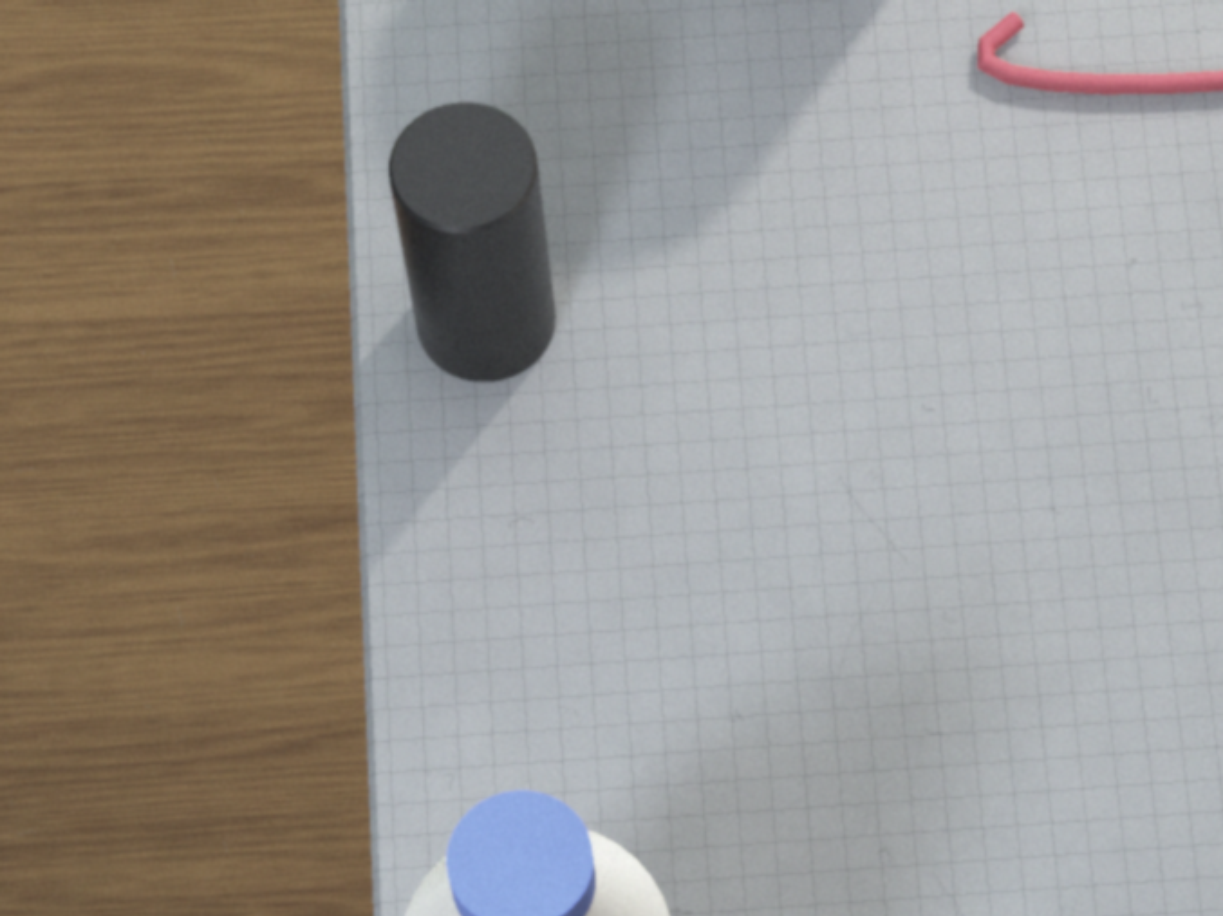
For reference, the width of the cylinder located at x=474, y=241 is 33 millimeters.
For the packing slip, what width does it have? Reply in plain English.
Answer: Using the given value, 33 millimeters.
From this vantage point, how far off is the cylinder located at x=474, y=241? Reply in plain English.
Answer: 1006 millimeters.
